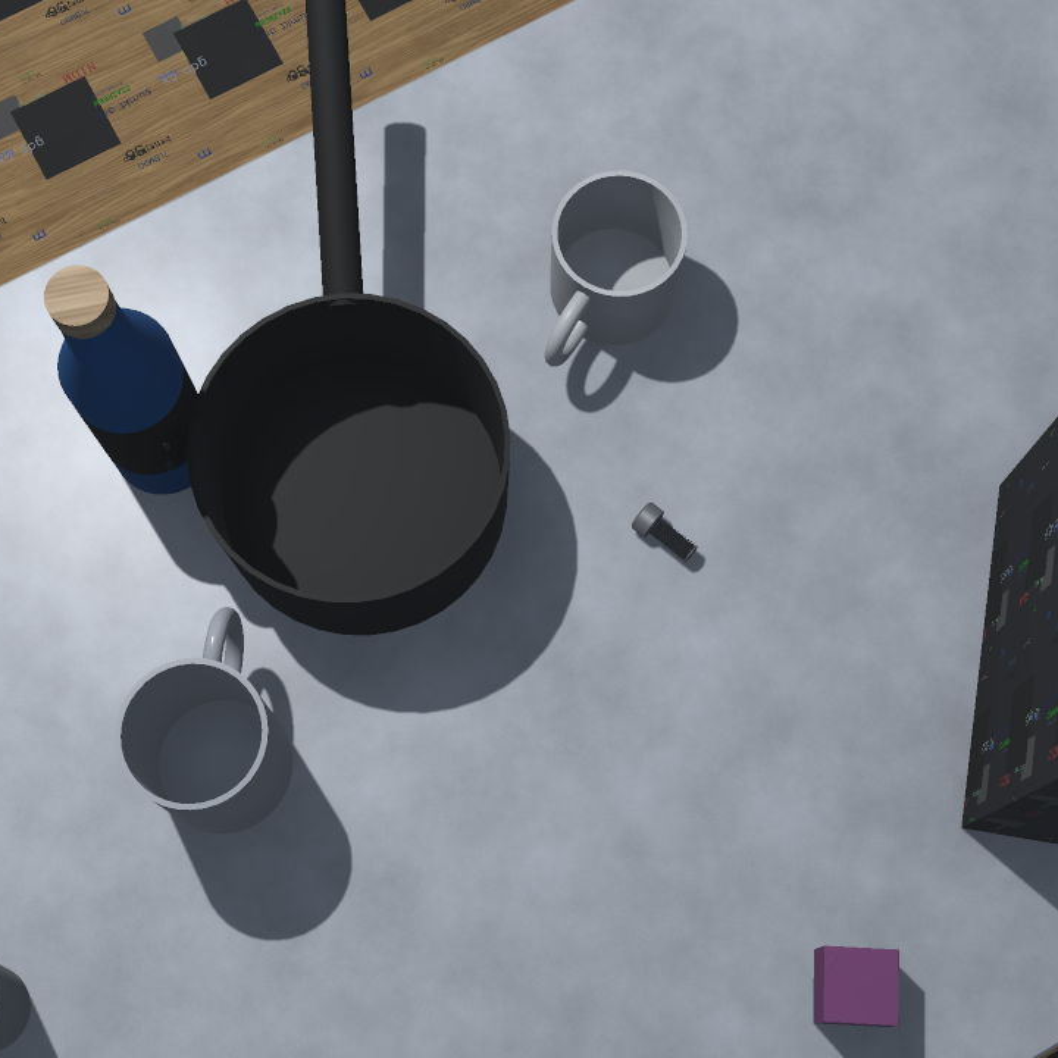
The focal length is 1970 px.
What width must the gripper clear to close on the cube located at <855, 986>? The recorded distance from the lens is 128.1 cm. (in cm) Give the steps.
Depth = 128.1 cm (as stated)
Endpoints: (815, 985), (899, 987)
Span in the image = √((899 − 815)² + (987 − 985)²) = 84 px
Real span = depth × span in the image / focal length = 128.1 × 84 / 1970 = 5.5 cm
